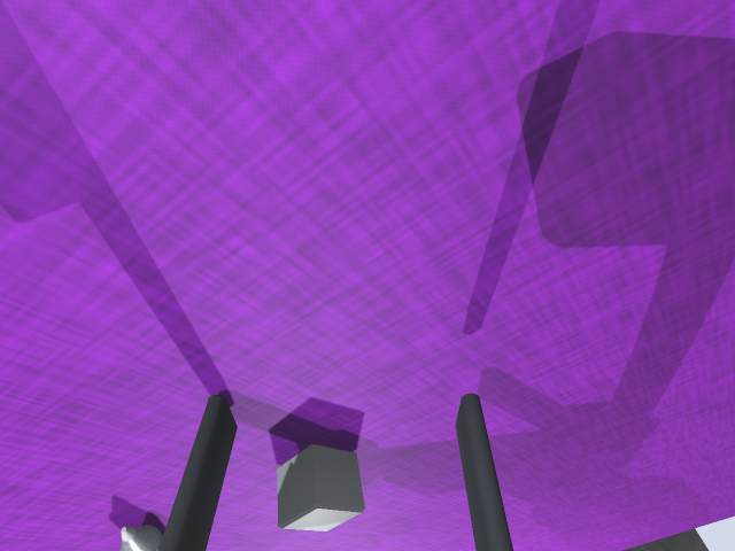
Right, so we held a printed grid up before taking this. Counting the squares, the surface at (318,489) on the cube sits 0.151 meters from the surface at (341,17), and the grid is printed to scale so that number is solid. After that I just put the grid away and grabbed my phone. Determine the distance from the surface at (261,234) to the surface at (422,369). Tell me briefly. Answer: It comes to 0.078 meters.
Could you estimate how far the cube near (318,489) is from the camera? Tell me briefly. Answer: That's 0.157 meters.
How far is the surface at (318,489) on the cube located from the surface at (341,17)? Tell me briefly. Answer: No need to estimate: it's 0.151 meters.
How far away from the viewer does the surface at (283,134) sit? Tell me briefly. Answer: The camera is 0.078 meters from the surface at (283,134).
